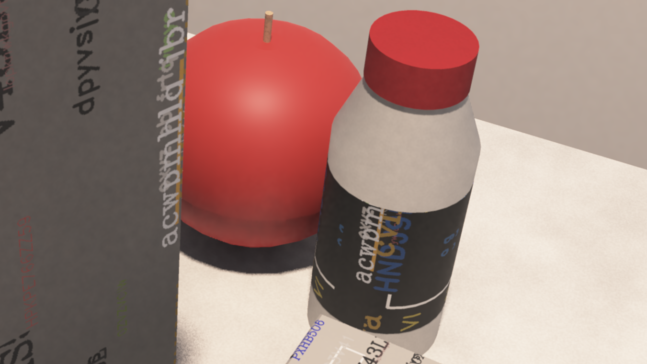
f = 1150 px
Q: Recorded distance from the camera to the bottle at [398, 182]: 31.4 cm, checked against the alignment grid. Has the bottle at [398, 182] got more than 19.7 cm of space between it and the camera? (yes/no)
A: yes
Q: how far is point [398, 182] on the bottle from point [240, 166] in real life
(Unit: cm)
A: ~5.9 cm
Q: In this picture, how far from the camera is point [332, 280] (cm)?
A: ~34.7 cm
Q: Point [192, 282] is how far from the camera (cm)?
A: ~38.1 cm
